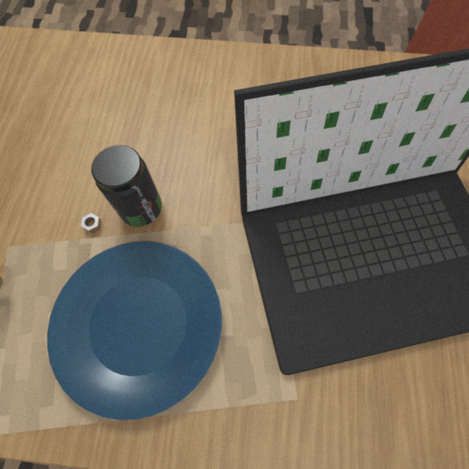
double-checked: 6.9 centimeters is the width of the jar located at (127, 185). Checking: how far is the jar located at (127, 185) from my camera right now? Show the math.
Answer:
Real size ~ 6.9 cm (your figure)
Edge pixels: (107, 200), (148, 170)
Size in the image = sqrt((148 - 107)**2 + (200 - 170)**2) = 51 px
Focal length ~ 350 px
Distance from the camera = focal length * real size / size in the image = 350 * 6.9 / 51 = 47.4 cm
